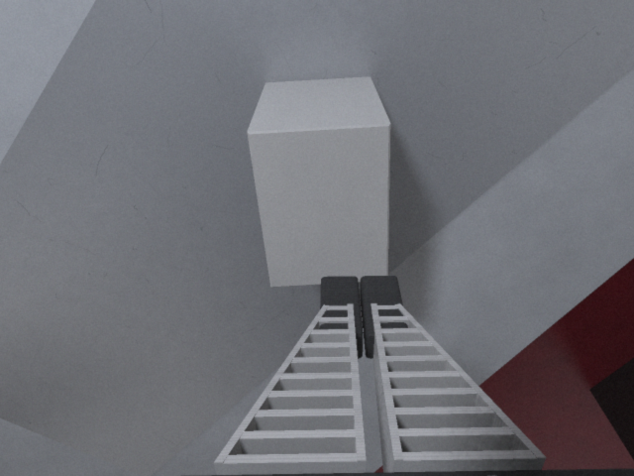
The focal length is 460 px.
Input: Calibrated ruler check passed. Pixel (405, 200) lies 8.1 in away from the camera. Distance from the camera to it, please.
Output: 8.1 in
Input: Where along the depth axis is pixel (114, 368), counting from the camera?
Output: 10.3 in
